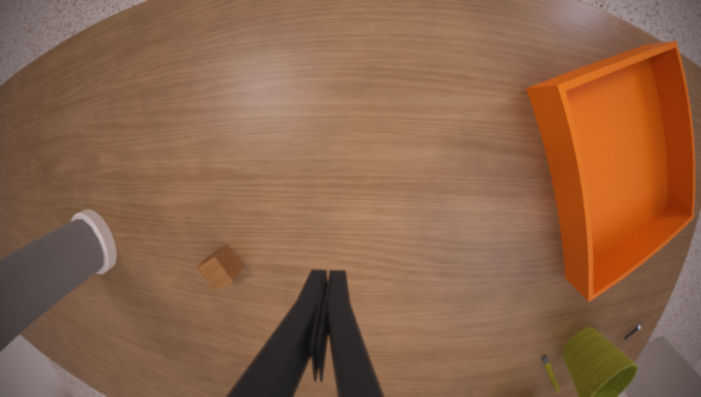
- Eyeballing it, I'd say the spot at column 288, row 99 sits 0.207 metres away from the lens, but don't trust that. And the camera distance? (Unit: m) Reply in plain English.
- 0.235 metres, roughly.
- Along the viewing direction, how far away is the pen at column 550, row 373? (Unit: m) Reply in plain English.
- Somewhere near 0.303 metres.
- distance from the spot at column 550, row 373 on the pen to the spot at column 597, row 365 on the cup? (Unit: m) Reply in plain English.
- 0.095 metres or so.
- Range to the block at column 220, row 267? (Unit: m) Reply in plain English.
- Depth: 0.253 metres.
